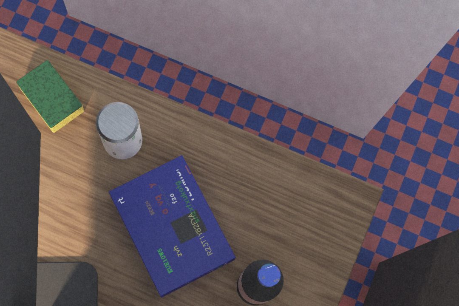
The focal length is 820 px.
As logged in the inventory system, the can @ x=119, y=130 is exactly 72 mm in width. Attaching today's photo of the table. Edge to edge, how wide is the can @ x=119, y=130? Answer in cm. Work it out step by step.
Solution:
Physical size ~ 7.2 cm (as stated)
No estimate is needed, so the answer is 7.2 cm.
